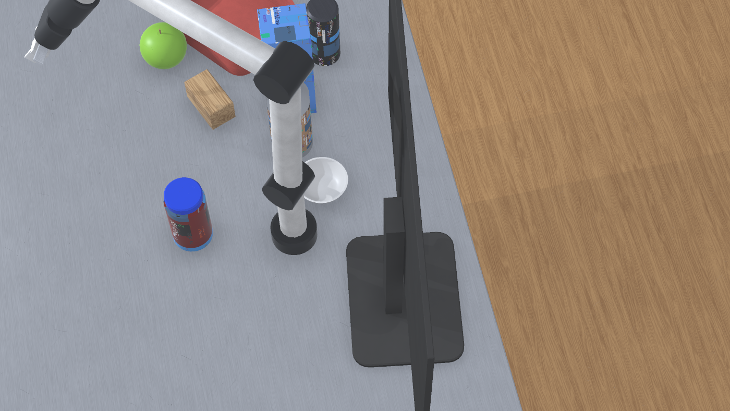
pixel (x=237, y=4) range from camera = 8.1 feet
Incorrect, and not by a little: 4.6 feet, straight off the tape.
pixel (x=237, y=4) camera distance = 4.6 feet
